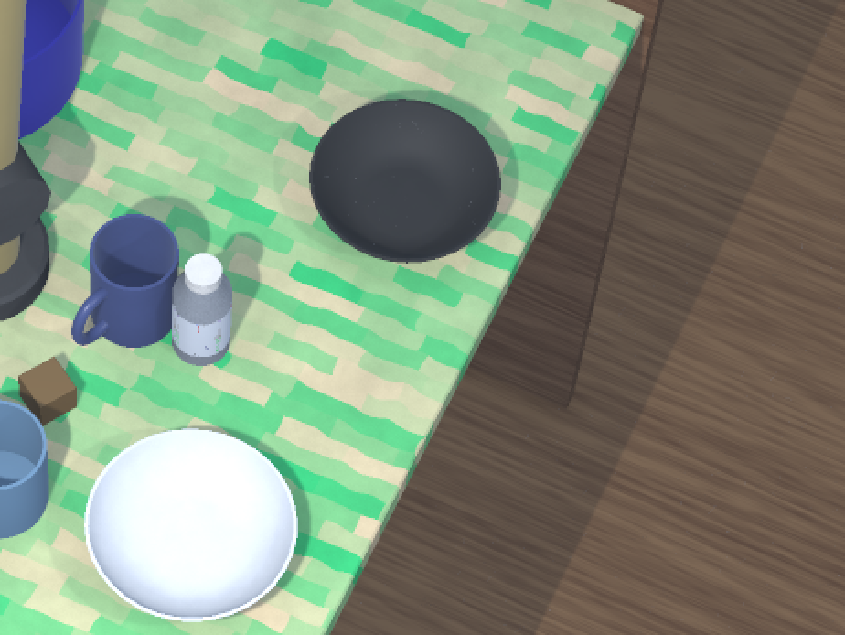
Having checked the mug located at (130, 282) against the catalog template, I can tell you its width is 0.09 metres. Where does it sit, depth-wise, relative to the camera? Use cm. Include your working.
Actual size = 9.0 cm, as given
Endpoints: (89, 276), (173, 288)
Apparent size = √((173 - 89)² + (288 - 276)²) = 85 px
Focal length ≈ 3490 px
Distance = focal length × actual size / apparent size = 3490 × 9.0 / 85 = 369.5 cm
